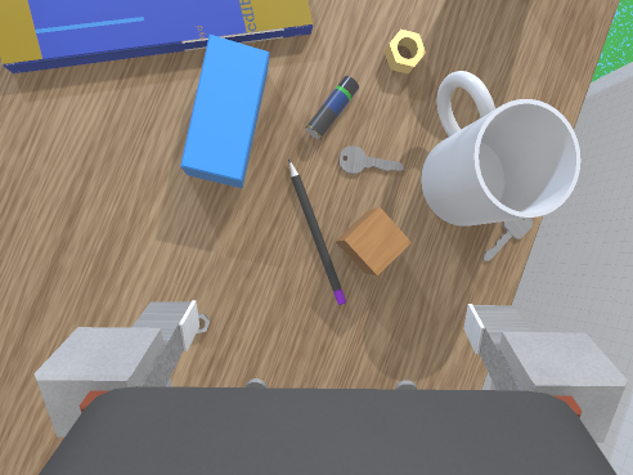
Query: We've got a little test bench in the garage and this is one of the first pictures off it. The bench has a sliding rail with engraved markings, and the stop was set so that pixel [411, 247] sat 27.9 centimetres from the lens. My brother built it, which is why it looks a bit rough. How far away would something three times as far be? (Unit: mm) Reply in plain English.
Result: That would be 837 mm.
